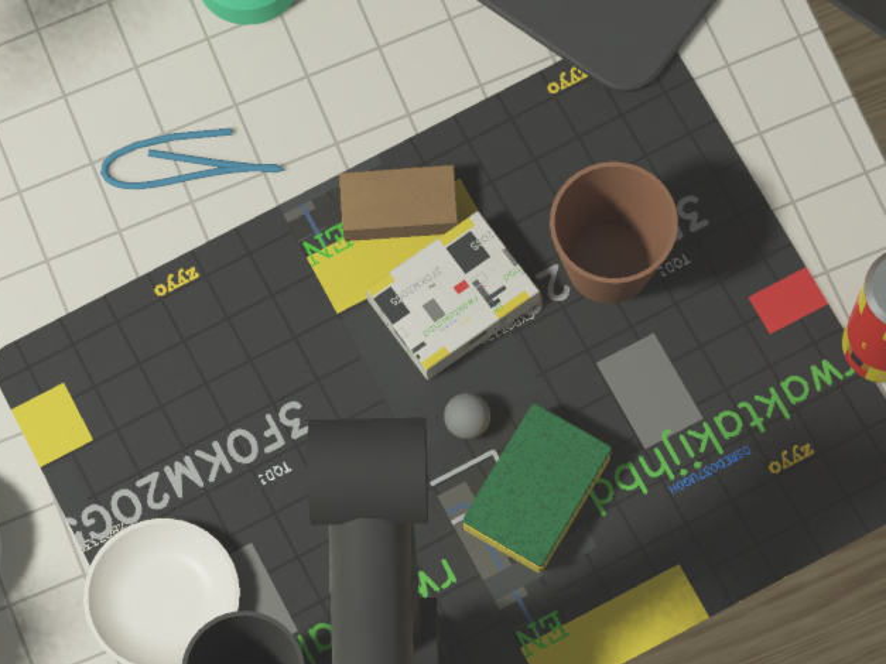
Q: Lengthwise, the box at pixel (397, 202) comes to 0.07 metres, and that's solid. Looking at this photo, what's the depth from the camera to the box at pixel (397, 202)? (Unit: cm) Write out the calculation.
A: Real size = 7.0 cm (given)
Edges: (342, 207), (455, 199)
Size in pixels = √((455 − 342)² + (207 − 199)²) = 113 px
Focal length ≈ 3000 px
Distance = focal length × real size / size in pixels = 3000 × 7.0 / 113 = 185.8 cm
